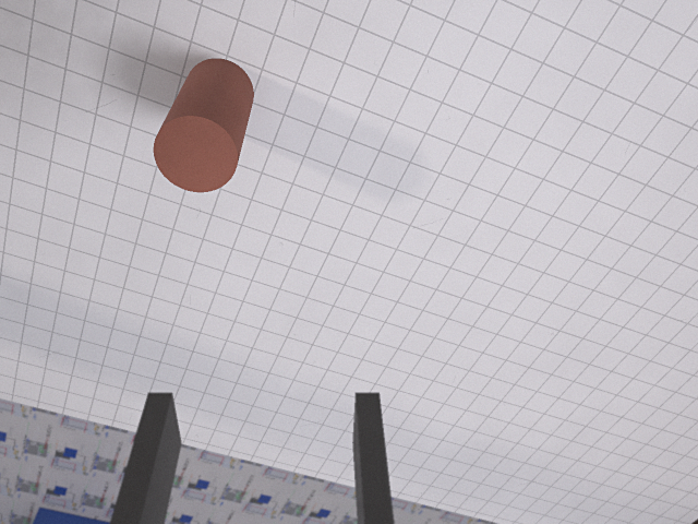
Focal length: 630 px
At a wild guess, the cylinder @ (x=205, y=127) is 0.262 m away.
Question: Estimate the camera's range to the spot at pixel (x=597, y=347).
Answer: 0.357 m

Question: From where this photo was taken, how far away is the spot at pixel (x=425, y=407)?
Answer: 0.382 m

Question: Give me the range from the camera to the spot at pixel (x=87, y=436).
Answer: 1.417 m

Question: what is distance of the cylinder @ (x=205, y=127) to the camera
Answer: 0.209 m

